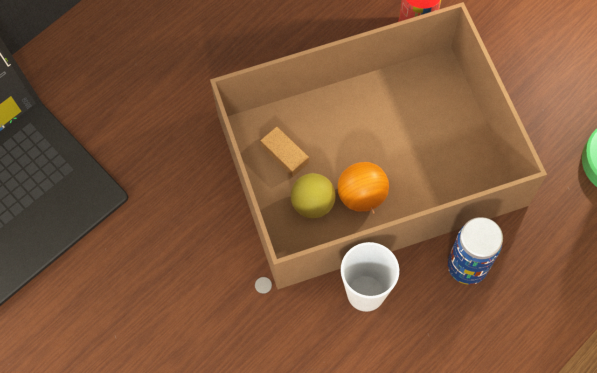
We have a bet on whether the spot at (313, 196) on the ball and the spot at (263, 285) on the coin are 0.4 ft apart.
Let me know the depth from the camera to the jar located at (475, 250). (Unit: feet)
4 ft.
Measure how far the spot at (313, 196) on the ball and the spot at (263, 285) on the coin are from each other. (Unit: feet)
0.5 ft.
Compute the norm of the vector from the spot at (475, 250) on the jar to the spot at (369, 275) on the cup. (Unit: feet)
0.6 ft.
